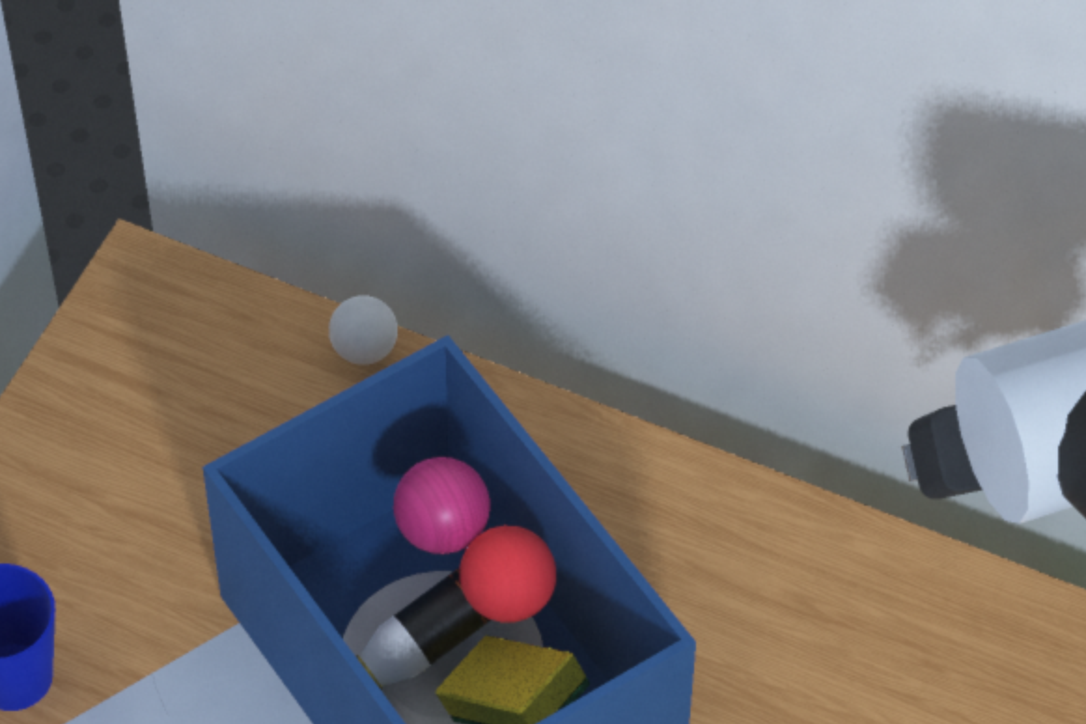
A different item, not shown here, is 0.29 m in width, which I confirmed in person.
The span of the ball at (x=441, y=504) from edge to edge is 0.07 m.
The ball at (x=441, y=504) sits 2.34 m from the camera.
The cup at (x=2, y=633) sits 2.45 m from the camera.
